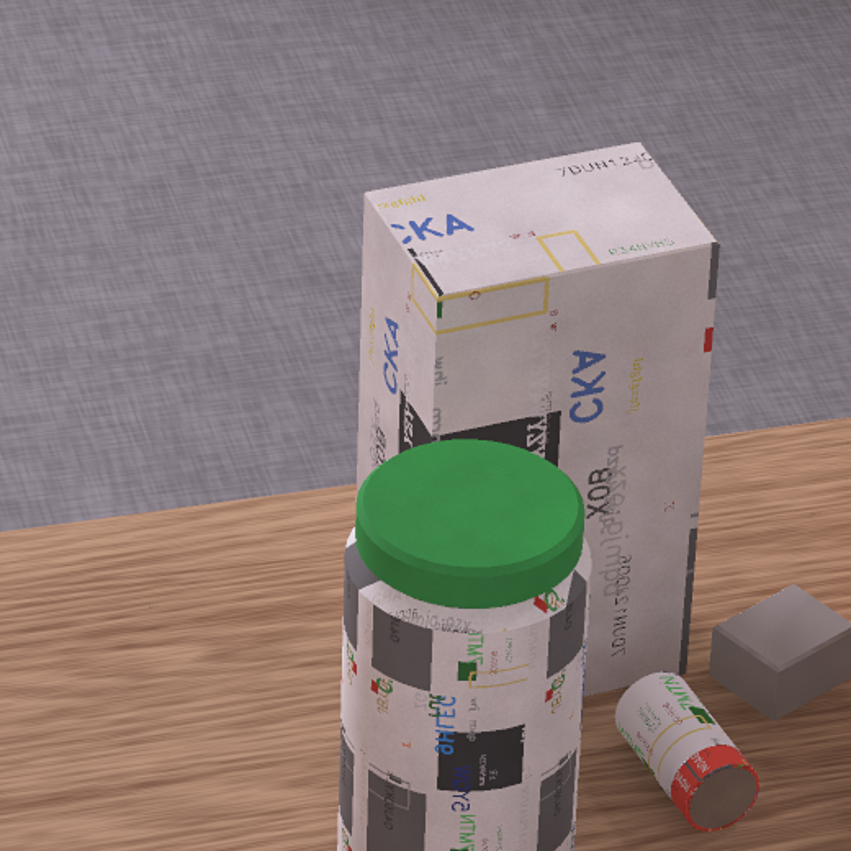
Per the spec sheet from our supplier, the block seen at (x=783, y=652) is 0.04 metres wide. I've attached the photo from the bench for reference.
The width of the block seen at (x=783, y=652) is 0.04 metres.
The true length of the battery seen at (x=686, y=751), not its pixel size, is 0.05 metres.
